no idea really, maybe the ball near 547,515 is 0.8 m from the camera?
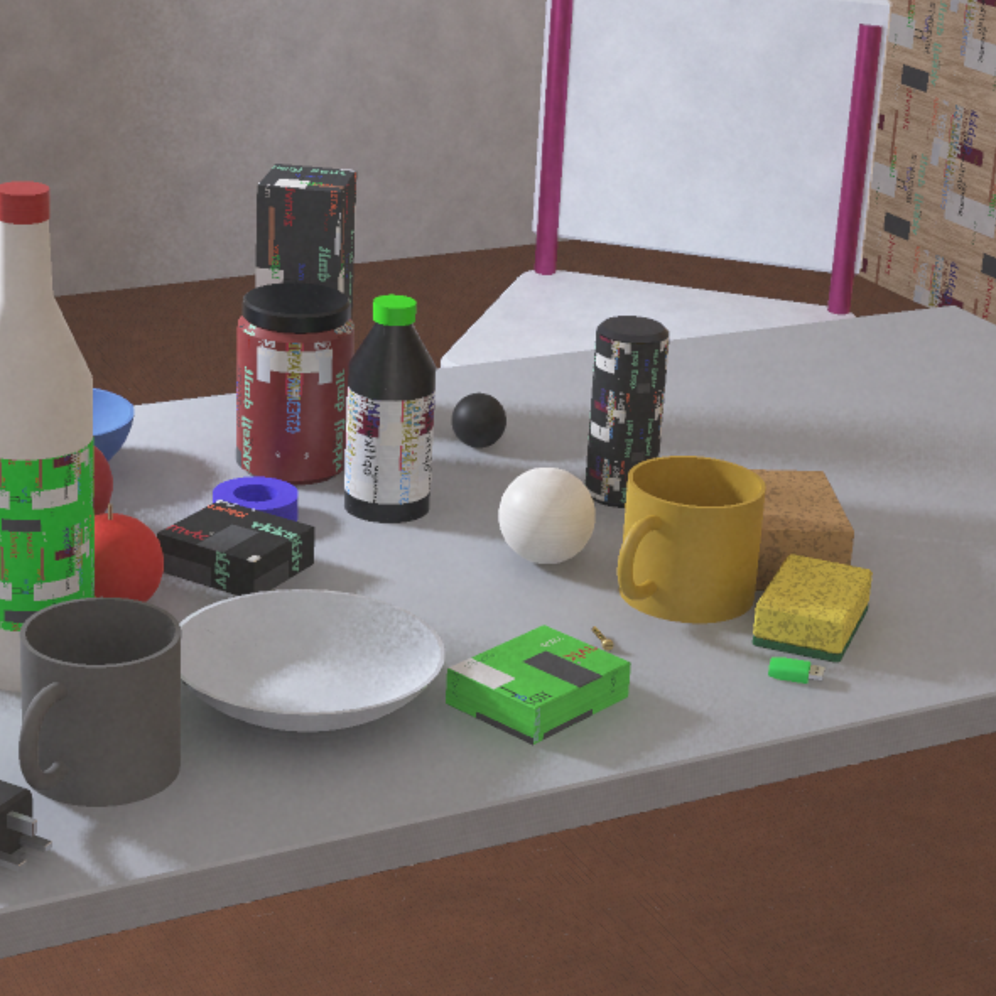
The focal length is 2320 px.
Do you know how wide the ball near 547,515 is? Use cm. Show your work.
Distance ≈ 158.0 cm
Edges: (498, 515), (595, 515)
Size in pixels = 595 − 498 = 97 px
Real size = distance × size in pixels ÷ focal length = 158.0 × 97 ÷ 2320 = 6.6 cm
